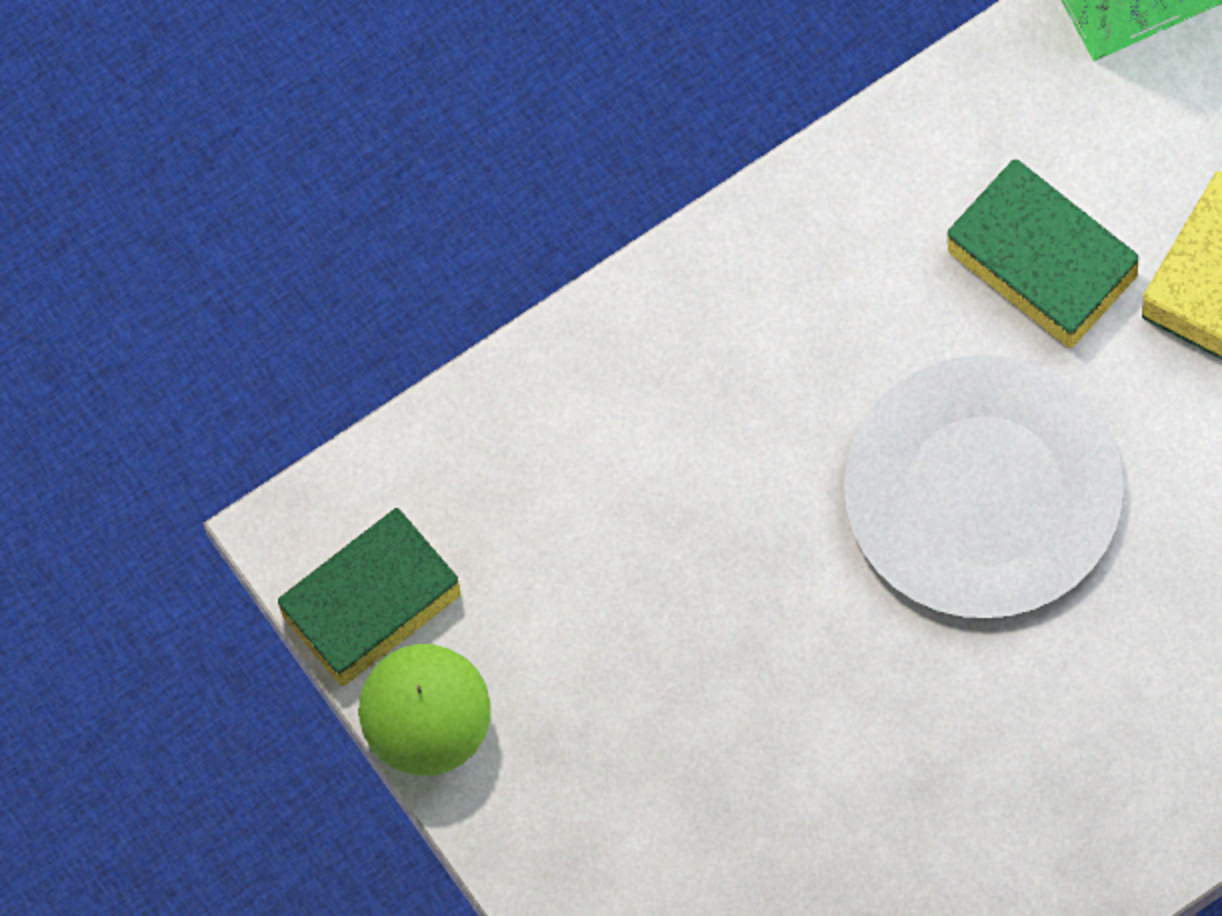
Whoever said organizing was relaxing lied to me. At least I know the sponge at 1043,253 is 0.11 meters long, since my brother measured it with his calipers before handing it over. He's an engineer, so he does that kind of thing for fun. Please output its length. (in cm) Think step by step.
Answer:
Physical span ~ 11.0 cm (as stated)
So the length is 11.0 cm.
